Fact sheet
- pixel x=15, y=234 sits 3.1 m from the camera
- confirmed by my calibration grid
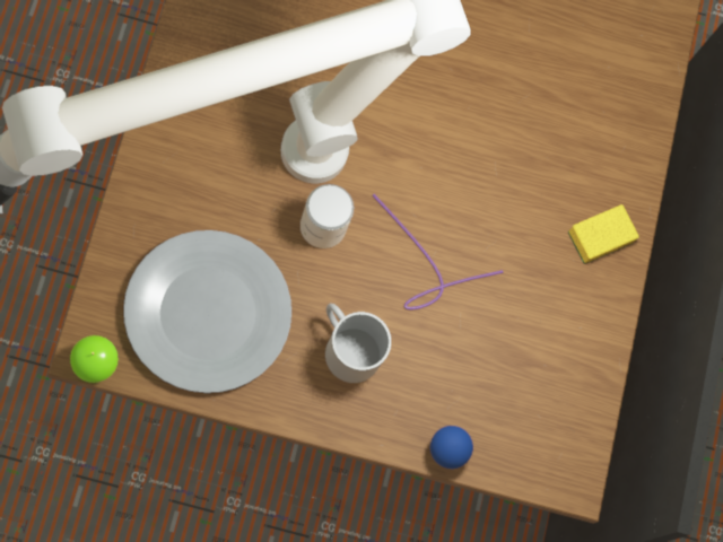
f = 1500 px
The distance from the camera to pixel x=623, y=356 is 2.44 m.
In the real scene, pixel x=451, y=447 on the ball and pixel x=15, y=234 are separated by 1.22 m, point to point.
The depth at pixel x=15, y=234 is 3.1 m.
